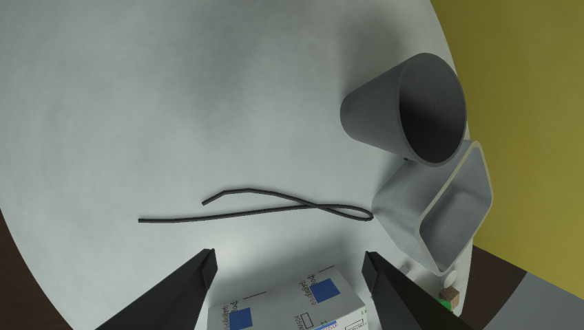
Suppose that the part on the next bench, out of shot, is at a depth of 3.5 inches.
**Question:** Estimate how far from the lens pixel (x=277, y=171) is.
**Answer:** 9.4 inches

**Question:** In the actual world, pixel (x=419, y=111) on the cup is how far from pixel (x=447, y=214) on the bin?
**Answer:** 7.5 inches

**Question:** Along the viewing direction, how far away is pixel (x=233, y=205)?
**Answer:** 9.1 inches

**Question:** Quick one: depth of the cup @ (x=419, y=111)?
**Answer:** 8 inches

